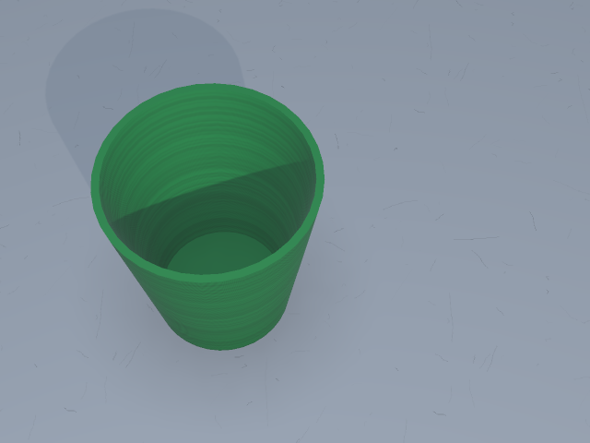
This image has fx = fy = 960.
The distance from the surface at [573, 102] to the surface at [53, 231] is 26.2 cm.
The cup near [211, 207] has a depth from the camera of 42.6 cm.
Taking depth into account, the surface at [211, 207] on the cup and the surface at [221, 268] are 2.8 cm apart.
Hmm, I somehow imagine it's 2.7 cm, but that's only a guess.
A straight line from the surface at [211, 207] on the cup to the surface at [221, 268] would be 2.8 cm long.
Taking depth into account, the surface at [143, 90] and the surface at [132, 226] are 12 cm apart.
